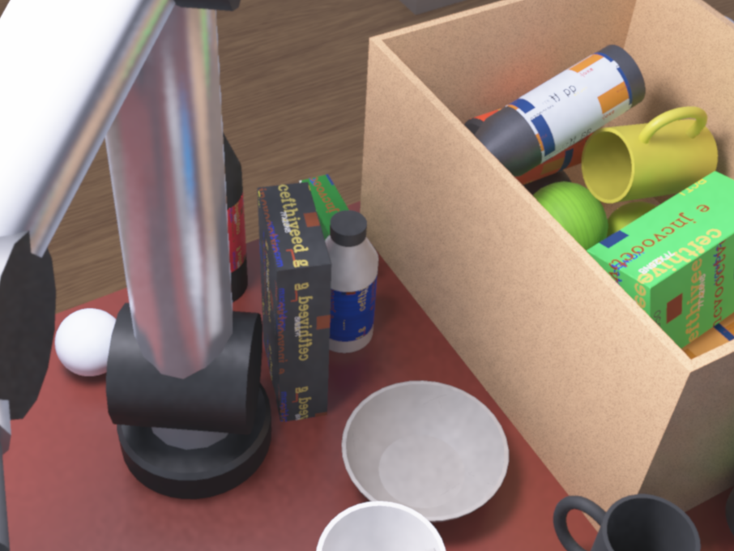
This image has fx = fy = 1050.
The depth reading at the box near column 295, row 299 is 76 centimeters.
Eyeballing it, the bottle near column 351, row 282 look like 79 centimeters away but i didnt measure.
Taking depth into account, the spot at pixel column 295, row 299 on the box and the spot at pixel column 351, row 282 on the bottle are 10 centimeters apart.
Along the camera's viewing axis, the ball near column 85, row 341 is 85 centimeters out.
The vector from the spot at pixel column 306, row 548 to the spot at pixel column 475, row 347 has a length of 23 centimeters.
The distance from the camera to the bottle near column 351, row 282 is 86 centimeters.
